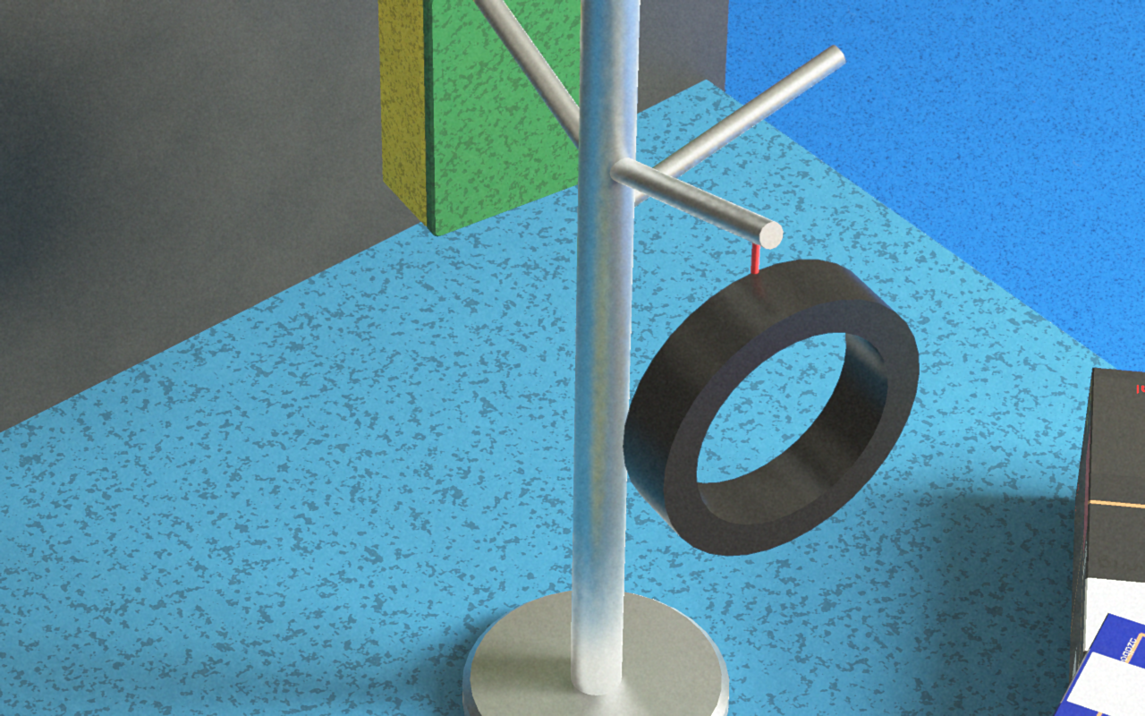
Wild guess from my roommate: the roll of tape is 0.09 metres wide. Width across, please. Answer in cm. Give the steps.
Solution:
Distance from the camera ≈ 125.6 cm
Edge pixels: (661, 516), (880, 297)
Size in pixels = √((880 - 661)² + (516 - 297)²) = 310 px
Focal length ≈ 3890 px
True size = distance from the camera × size in pixels / focal length = 125.6 × 310 / 3890 = 10.0 cm
